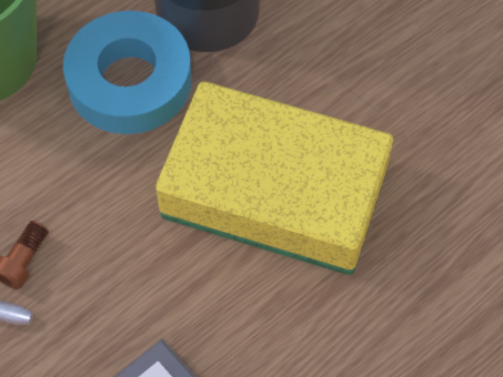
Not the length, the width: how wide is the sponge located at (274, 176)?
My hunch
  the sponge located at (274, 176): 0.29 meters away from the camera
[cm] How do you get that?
Depth ≈ 61.4 cm
Edges: (250, 245), (293, 106)
Span in the image = √((293 - 250)² + (245 - 106)²) = 145 px
Focal length ≈ 1200 px
Real span = depth · span in the image / focal length = 61.4 · 145 / 1200 = 7.4 cm
